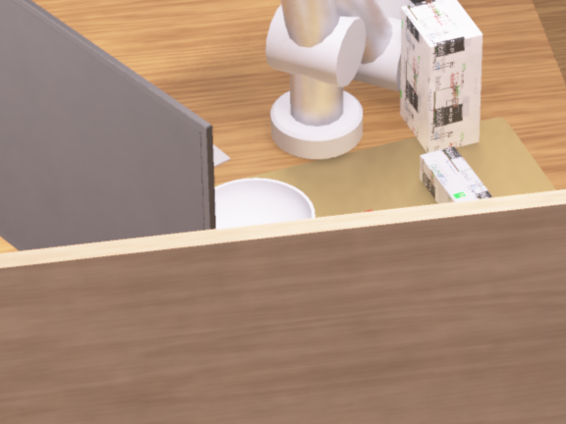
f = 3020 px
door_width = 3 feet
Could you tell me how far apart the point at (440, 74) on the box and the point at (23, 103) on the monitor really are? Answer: 1.9 feet
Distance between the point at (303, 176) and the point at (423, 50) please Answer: 0.7 feet
